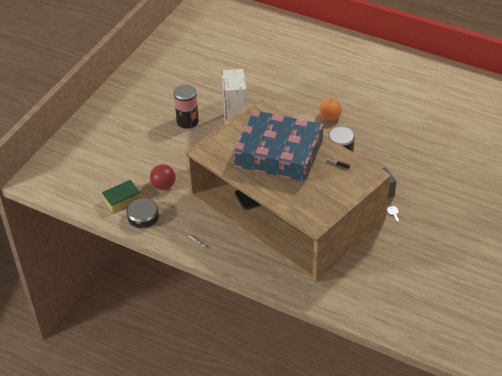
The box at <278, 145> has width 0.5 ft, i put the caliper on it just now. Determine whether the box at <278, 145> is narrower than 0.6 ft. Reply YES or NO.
YES
